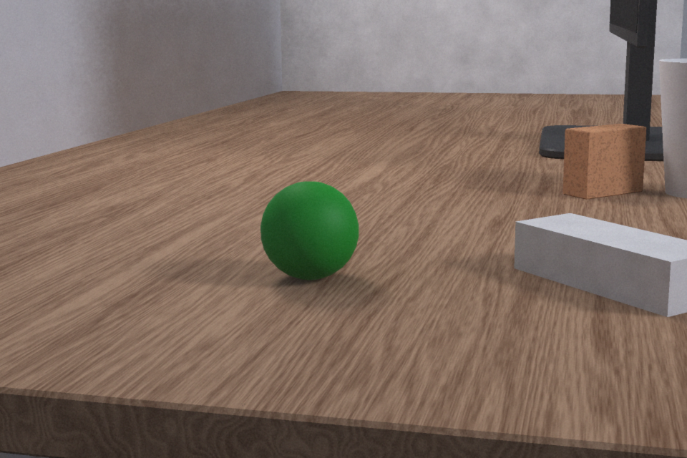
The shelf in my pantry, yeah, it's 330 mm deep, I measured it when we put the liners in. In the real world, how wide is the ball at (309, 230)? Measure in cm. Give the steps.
Distance ≈ 55.8 cm
Endpoints: (260, 230), (358, 230)
Span in the image = 358 - 260 = 98 px
Focal length ≈ 990 px
Physical span = distance · span in the image / focal length = 55.8 · 98 / 990 = 5.5 cm
